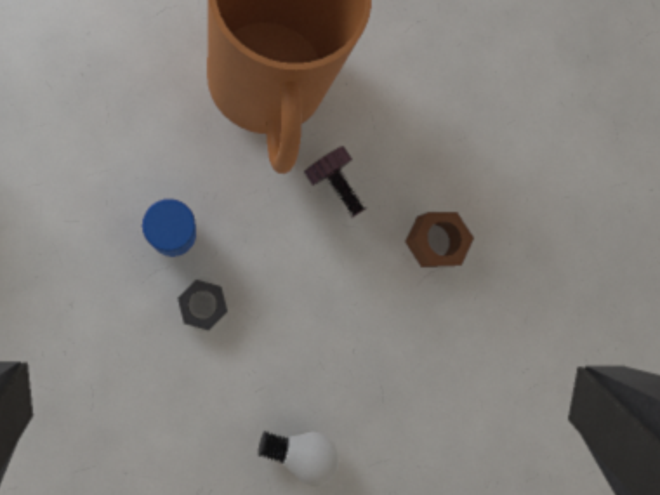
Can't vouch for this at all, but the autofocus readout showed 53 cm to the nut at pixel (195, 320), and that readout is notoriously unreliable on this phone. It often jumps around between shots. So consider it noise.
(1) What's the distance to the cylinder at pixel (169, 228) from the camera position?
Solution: 28.1 cm.
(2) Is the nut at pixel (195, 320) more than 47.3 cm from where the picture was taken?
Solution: No.
